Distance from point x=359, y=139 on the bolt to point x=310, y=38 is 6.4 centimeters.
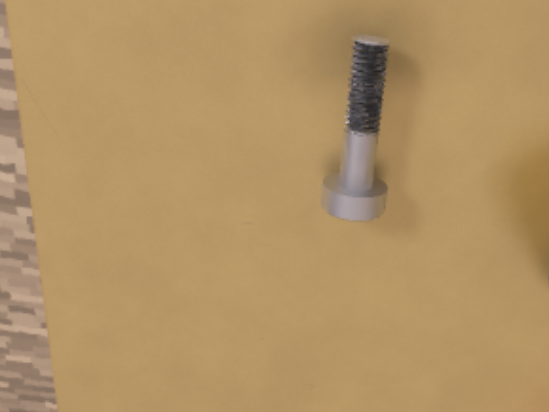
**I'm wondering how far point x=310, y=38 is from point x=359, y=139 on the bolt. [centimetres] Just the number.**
6.4

